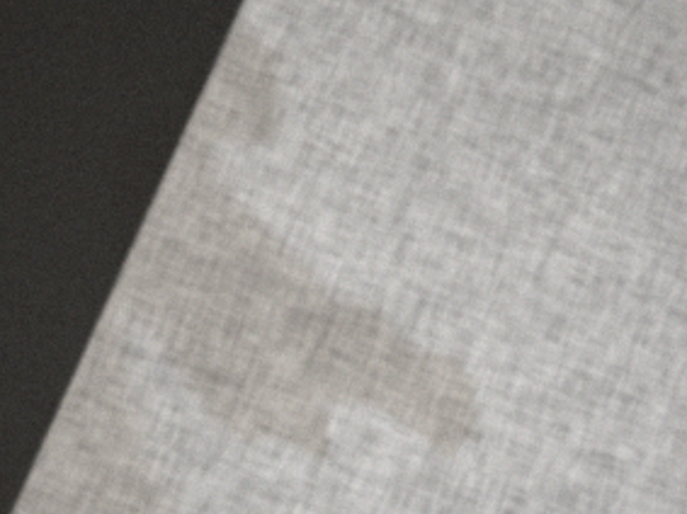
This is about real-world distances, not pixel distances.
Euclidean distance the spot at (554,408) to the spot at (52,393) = 116 cm
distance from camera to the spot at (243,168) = 32.7 cm
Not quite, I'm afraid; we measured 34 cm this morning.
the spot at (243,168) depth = 34 cm
